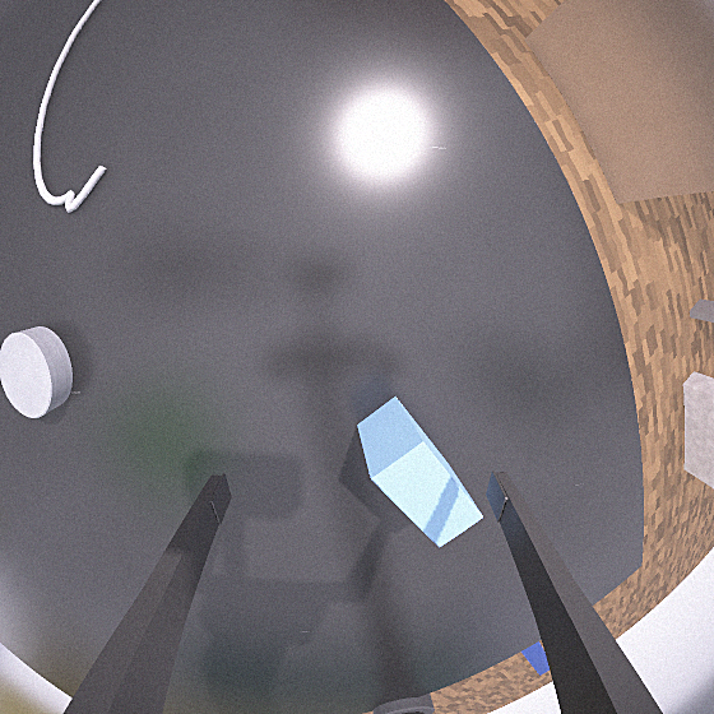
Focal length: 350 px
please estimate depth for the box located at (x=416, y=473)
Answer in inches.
5.9 inches

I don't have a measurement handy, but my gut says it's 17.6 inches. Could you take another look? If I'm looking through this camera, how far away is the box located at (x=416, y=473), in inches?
5.9 inches

